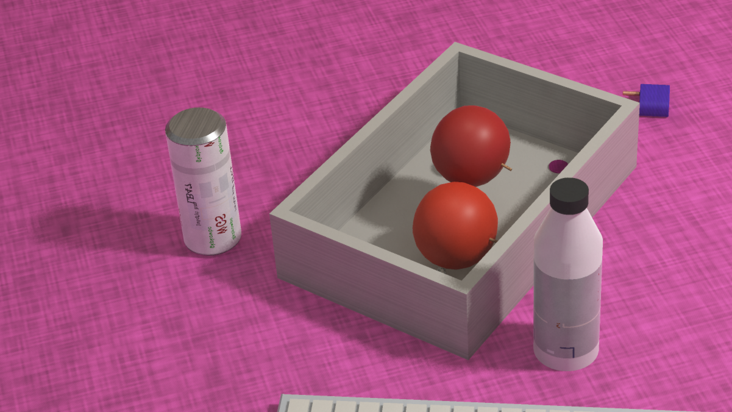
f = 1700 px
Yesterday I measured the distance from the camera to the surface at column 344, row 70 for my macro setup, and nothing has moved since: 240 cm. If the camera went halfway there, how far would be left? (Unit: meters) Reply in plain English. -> That comes to 1.2 m.
